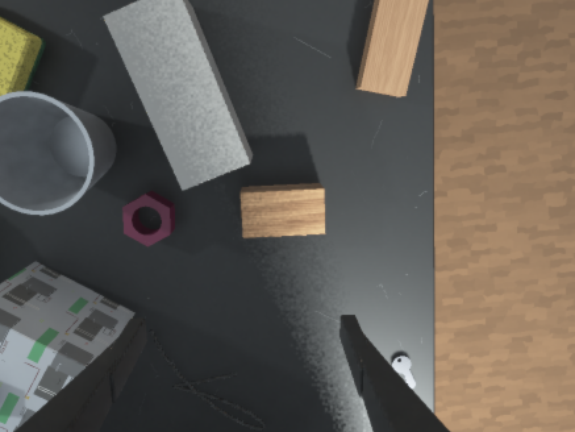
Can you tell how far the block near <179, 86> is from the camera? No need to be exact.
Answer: 31 centimetres
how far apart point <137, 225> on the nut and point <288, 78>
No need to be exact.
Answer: 18 centimetres
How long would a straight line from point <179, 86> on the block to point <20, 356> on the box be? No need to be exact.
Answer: 22 centimetres
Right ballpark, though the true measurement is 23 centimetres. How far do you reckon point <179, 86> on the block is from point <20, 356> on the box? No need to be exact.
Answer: 23 centimetres
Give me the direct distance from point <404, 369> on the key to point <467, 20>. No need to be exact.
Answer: 91 centimetres
